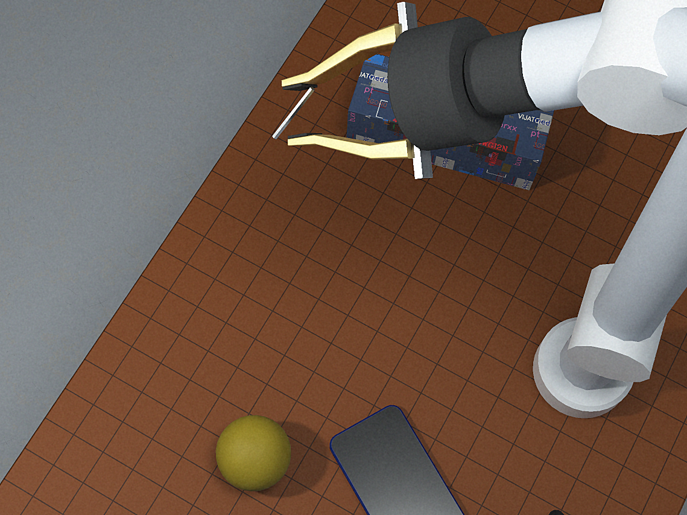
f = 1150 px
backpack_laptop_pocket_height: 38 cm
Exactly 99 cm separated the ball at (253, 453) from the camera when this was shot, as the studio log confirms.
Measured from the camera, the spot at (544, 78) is 68 cm away.
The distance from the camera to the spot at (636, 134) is 118 cm.
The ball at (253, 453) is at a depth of 99 cm.
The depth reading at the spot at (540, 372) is 106 cm.
